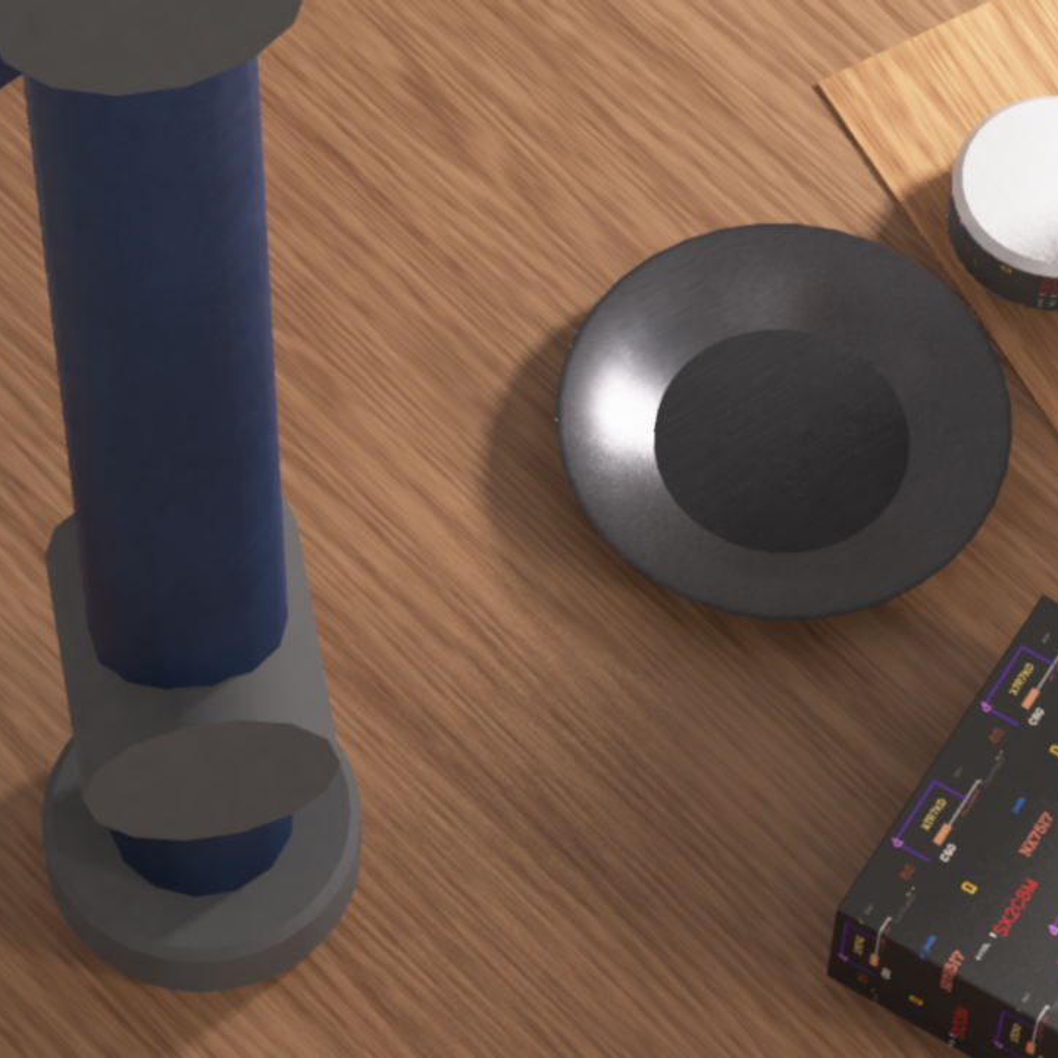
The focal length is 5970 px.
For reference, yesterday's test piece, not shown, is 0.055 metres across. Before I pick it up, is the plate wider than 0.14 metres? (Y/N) Y
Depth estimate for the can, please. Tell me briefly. 2.37 metres, roughly.
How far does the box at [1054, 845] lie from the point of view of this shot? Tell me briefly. It's 2.21 metres away.
